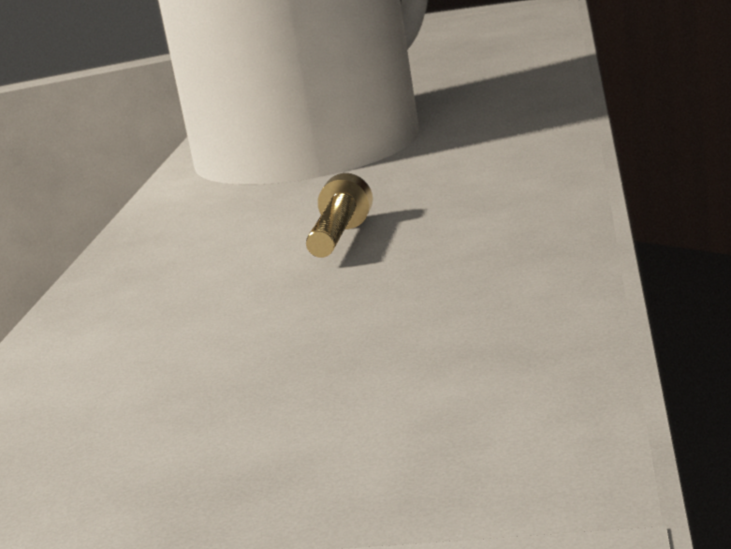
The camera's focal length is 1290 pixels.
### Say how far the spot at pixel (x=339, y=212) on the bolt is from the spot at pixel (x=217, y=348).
66 millimetres

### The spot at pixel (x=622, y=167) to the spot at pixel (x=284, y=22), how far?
4008 millimetres

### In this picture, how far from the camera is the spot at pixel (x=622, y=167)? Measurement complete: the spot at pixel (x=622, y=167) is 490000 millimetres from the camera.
It looks closer to 4311 millimetres, so I'd double-check that 490000 millimetres.

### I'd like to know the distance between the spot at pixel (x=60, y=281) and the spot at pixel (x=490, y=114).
177 millimetres

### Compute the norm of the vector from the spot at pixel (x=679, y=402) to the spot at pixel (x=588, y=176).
3015 millimetres

